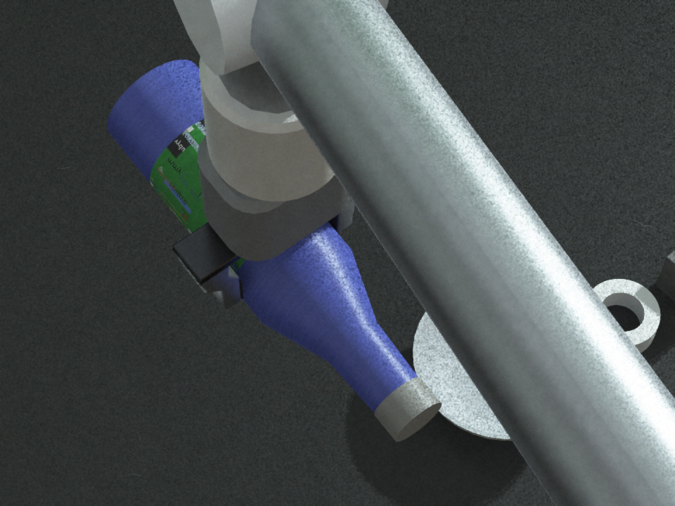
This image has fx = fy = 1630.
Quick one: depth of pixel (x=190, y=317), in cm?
118.8 cm
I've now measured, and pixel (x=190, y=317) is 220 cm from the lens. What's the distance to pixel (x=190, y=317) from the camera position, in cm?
220 cm
